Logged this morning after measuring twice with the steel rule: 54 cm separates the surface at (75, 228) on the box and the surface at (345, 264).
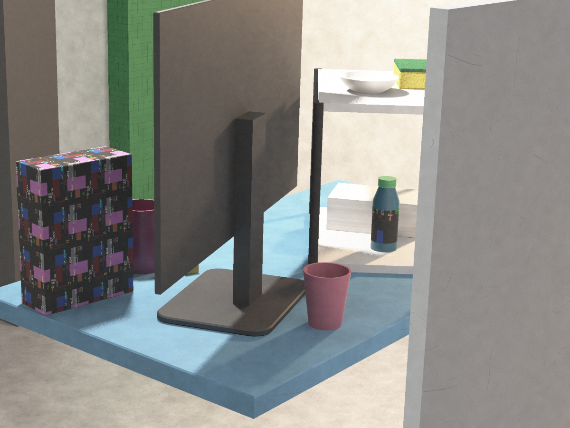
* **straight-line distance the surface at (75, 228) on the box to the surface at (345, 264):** 54 cm.
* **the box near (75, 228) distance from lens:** 189 cm.
